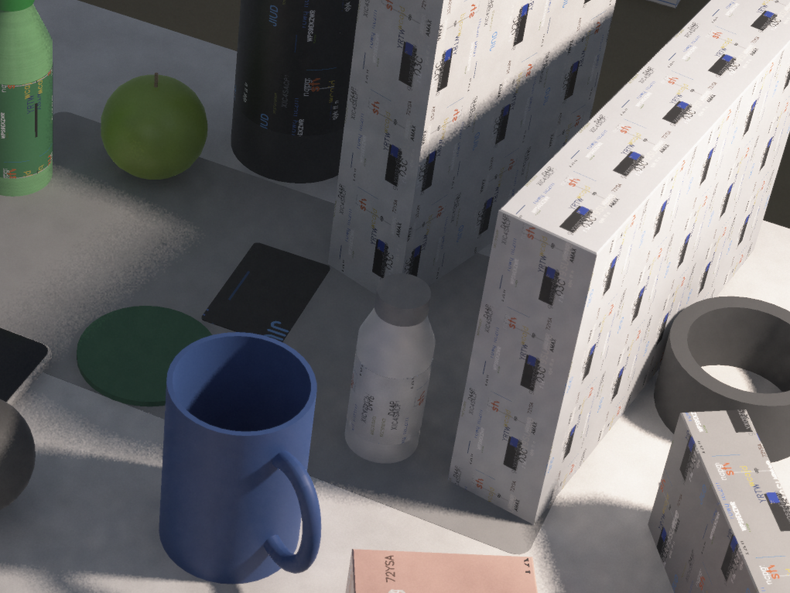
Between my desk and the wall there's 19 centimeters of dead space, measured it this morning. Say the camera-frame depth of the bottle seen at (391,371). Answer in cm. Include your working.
Real size ~ 4.2 cm
Edge pixels: (354, 362), (429, 374)
Apparent size = sqrt((429 - 354)**2 + (374 - 362)**2) = 76 px
Focal length ~ 1940 px
Depth = focal length * real size / apparent size = 1940 * 4.2 / 76 = 107.2 cm
